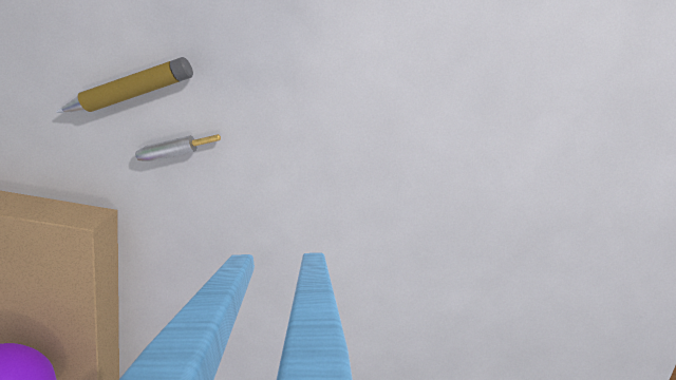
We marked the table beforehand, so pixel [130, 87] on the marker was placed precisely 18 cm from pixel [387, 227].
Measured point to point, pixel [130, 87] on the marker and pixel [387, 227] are 18 cm apart.
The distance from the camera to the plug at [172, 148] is 22.3 cm.
